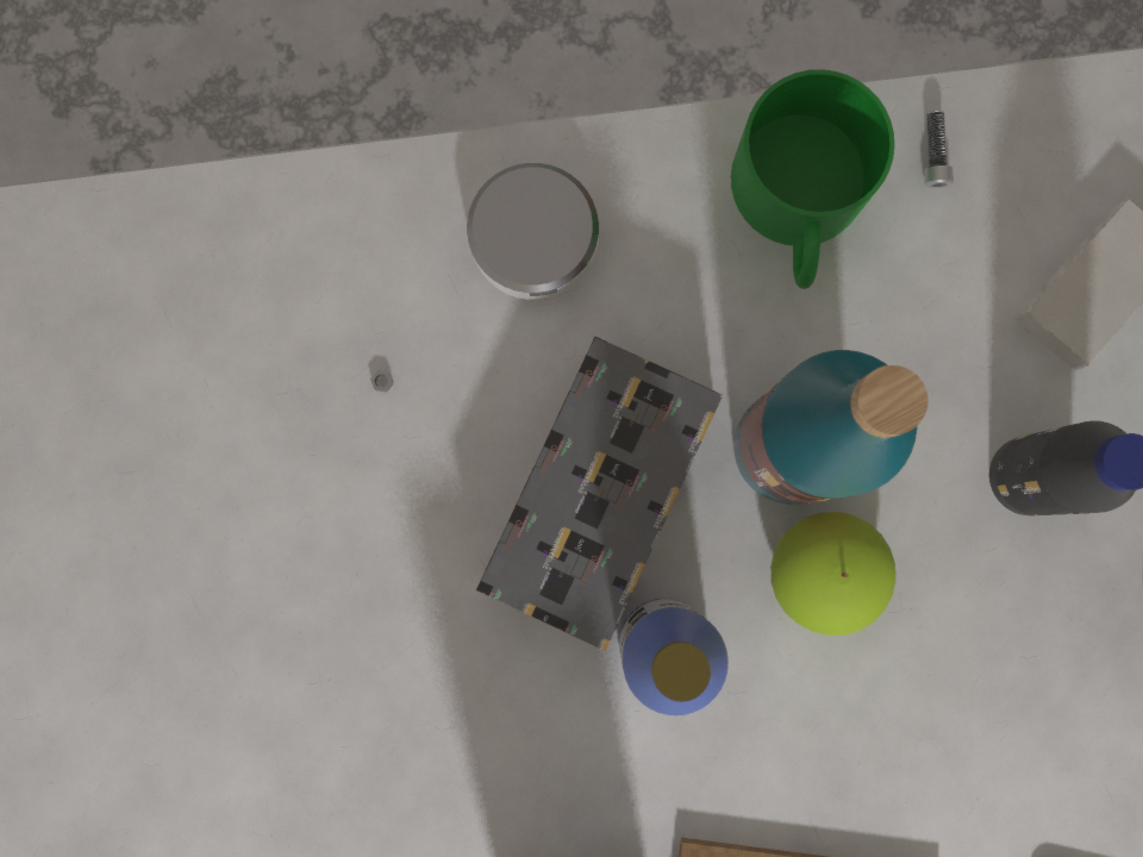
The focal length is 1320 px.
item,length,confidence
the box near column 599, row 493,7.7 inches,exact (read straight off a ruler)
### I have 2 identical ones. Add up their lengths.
15.4 inches.

